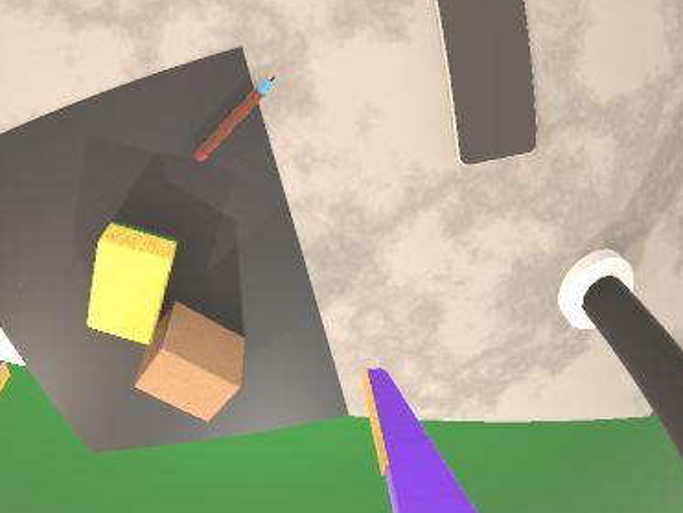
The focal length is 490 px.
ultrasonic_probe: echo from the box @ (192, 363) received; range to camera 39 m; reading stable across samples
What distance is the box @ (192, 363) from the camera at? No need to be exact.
About 39 cm, going by the photo. Is 39 m a typo?
